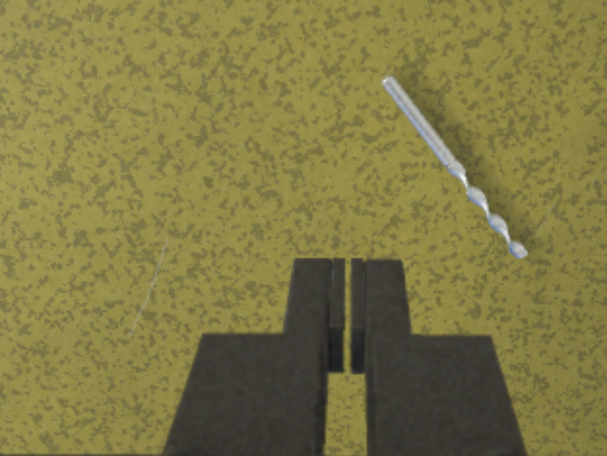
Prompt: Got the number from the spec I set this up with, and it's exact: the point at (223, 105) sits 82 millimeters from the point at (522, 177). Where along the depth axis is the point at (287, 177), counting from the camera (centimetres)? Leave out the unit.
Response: 20.1

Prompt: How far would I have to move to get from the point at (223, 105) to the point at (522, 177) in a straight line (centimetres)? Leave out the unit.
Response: 8.2

